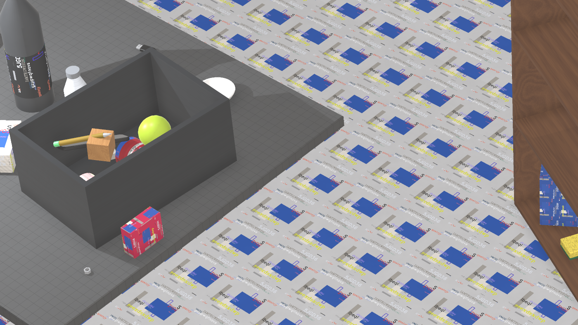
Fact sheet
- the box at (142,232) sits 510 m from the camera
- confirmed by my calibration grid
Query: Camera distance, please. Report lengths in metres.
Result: It looks closer to 4.49 m, so I'd double-check that 510 m.
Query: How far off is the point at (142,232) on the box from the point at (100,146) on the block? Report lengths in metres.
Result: ~0.21 m
